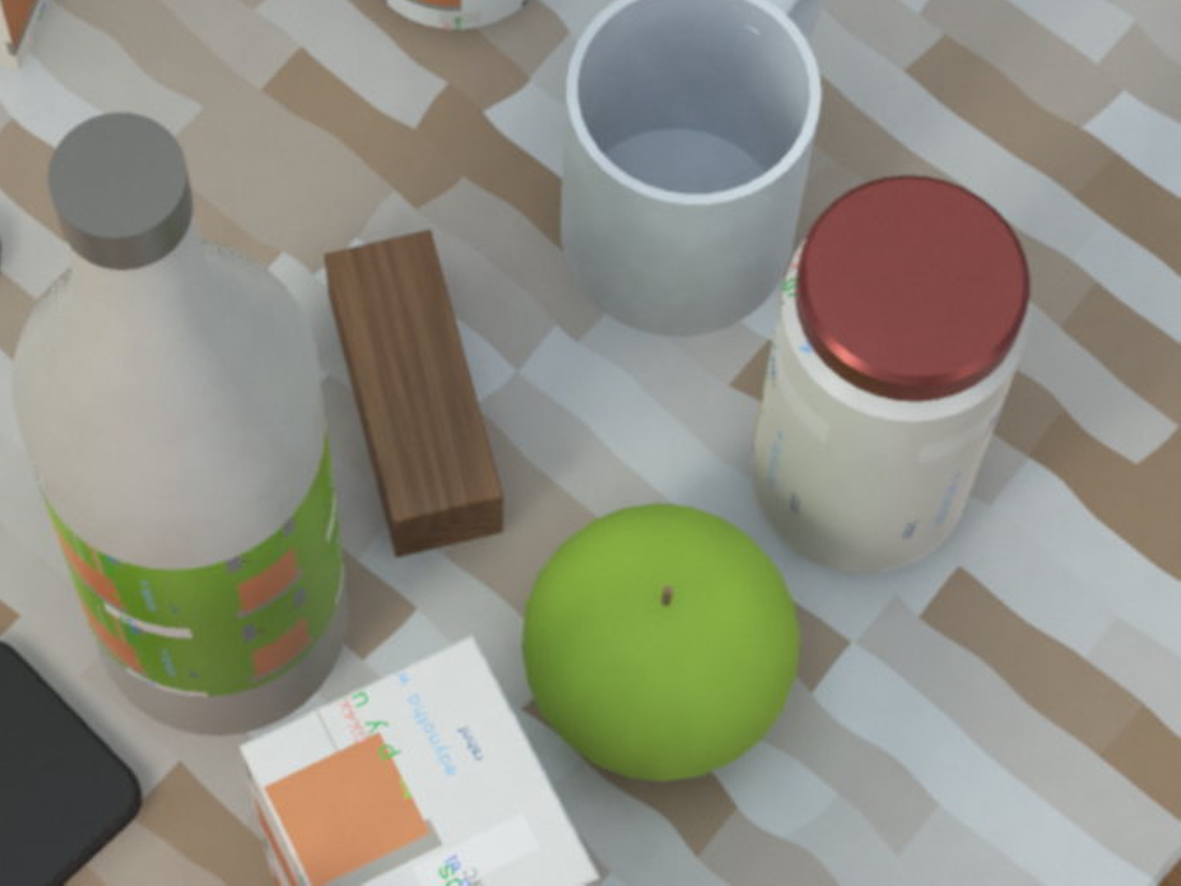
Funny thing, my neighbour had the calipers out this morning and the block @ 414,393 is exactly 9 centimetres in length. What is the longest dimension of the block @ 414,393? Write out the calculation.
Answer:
Actual size ≈ 9.0 cm (given)
Answer: 9.0 cm
